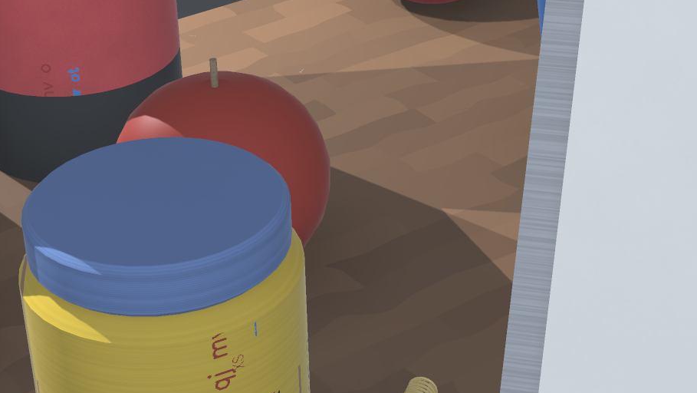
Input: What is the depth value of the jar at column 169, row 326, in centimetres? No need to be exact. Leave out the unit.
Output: 38
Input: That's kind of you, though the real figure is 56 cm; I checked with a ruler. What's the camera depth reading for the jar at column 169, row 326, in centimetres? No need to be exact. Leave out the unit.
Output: 56
